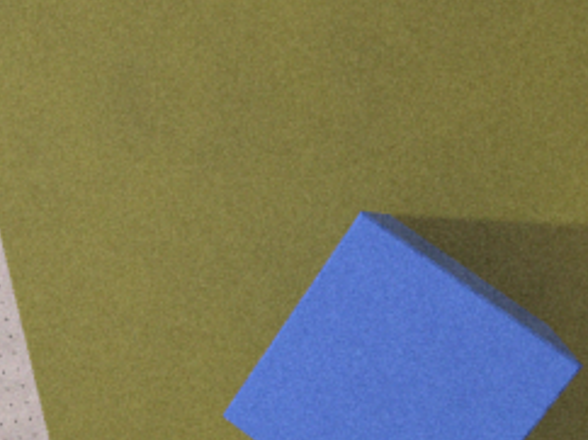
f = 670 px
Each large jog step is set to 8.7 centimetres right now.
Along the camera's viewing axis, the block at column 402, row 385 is 12.1 centimetres out.
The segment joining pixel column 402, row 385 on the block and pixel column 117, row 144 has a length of 10.8 centimetres.
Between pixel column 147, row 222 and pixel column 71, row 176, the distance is 2.5 centimetres.
